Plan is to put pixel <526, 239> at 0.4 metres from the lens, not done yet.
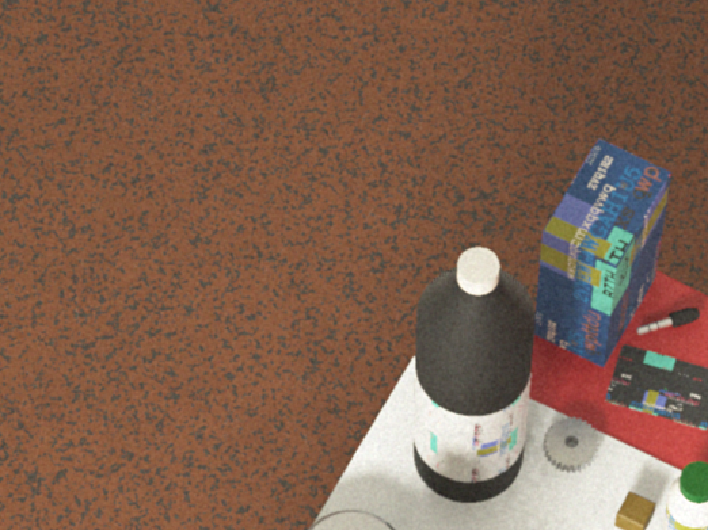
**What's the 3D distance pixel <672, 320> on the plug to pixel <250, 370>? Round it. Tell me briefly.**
Going straight from pixel <672, 320> on the plug to pixel <250, 370> covers 0.8 metres.

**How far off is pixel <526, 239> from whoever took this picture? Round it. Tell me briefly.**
Measured from the camera, pixel <526, 239> is 3.6 metres away.

